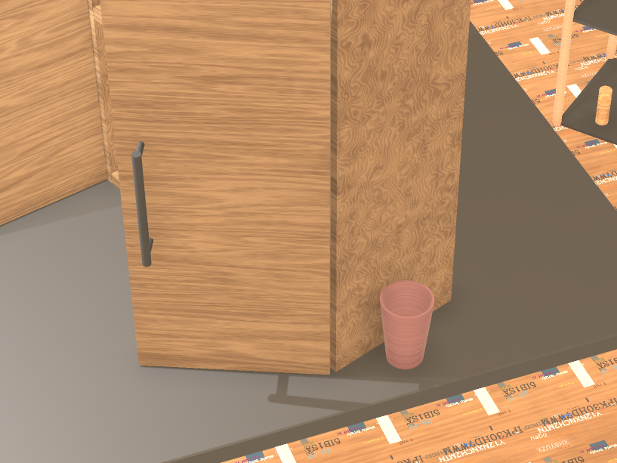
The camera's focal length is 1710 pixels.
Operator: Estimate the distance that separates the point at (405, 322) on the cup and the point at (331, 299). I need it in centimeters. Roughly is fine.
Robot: Roughly 10 cm.
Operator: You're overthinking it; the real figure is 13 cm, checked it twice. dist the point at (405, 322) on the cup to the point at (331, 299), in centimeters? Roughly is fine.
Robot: 13 cm.
